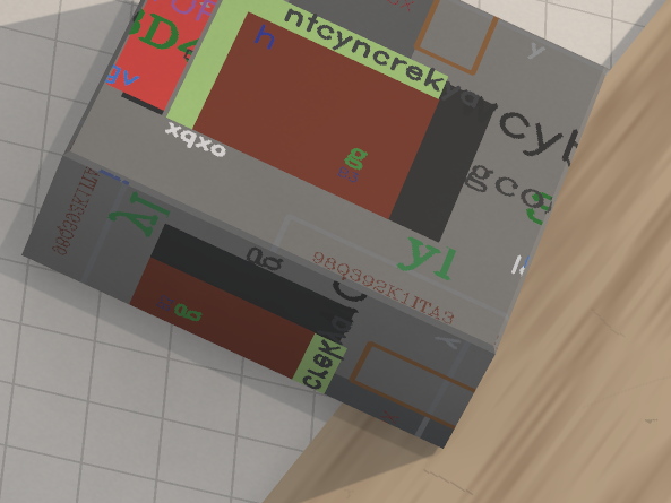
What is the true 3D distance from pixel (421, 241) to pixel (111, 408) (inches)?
about 2 inches
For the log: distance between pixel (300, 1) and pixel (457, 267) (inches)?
about 2 inches
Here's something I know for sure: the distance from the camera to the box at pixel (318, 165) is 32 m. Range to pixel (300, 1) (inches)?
about 33 inches
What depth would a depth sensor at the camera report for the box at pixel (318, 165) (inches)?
I think there's been a mix-up: it looks like 32 inches, not 32 m.
